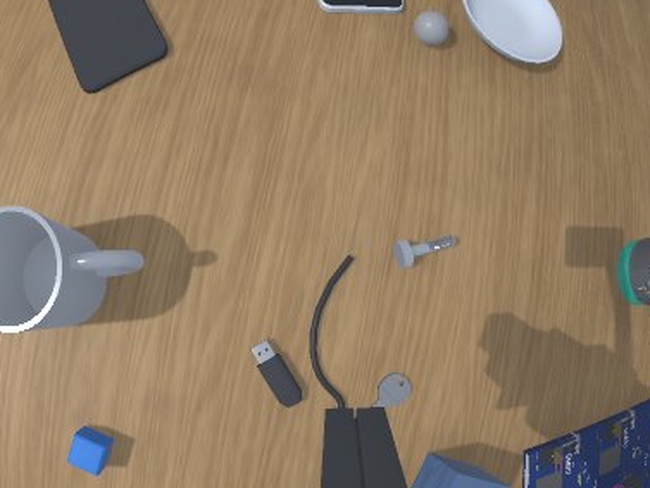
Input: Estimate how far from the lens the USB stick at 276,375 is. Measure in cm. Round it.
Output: 28 cm
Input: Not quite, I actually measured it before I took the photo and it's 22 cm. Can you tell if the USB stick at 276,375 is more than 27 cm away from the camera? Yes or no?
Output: no
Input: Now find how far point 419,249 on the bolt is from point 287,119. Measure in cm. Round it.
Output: 10 cm
